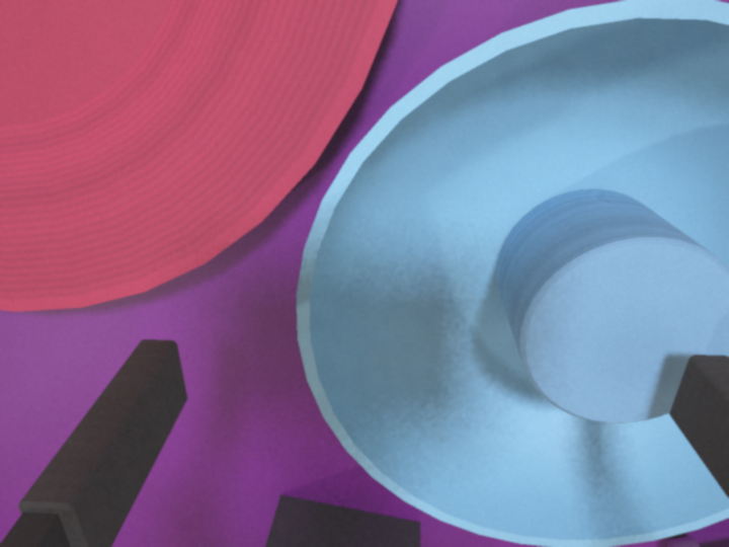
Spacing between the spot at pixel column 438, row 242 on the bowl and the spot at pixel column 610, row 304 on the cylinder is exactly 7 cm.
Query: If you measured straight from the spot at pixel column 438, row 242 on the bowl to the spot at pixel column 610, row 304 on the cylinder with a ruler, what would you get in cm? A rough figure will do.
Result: 7
